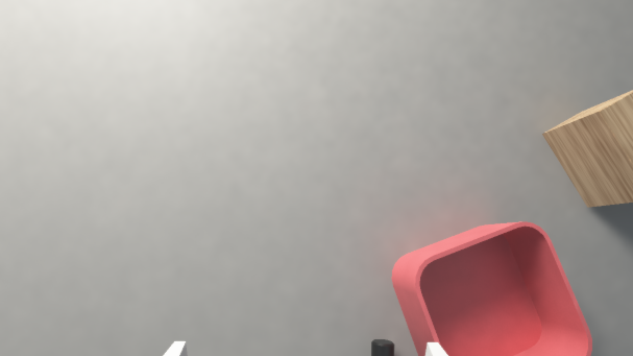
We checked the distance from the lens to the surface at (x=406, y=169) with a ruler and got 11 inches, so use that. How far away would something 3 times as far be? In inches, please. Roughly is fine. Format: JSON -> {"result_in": 33}
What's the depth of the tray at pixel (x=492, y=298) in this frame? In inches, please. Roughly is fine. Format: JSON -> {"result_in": 11}
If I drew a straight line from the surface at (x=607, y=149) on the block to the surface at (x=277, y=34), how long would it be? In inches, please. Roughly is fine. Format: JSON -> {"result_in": 10}
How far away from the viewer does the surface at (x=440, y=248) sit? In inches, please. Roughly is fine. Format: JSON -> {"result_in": 9}
